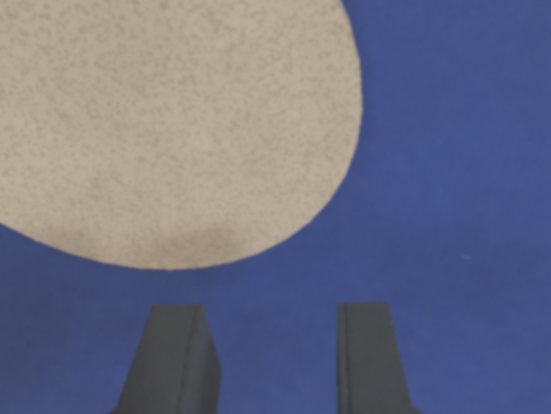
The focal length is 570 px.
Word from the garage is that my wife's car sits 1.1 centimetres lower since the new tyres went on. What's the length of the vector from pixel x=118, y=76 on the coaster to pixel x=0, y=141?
3.1 centimetres
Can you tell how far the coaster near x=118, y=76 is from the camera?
10.9 centimetres
